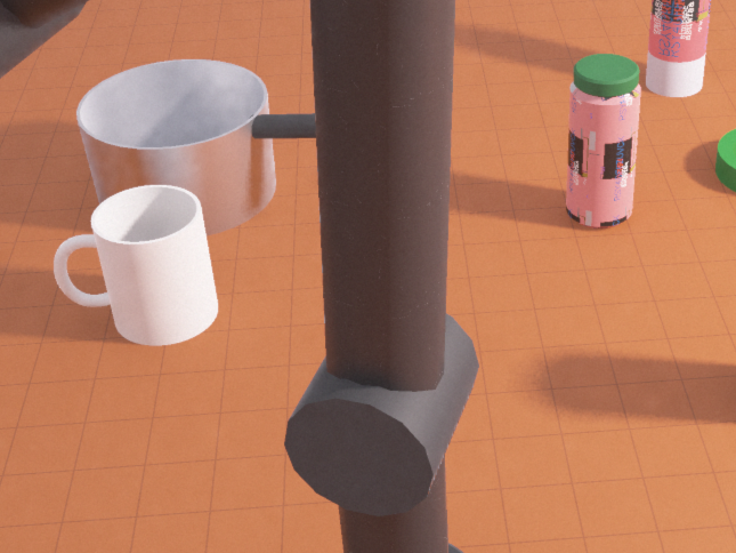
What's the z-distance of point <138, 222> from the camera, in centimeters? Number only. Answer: 104.1
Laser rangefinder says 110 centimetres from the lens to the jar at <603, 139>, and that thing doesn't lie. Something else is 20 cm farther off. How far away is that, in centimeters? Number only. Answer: 130
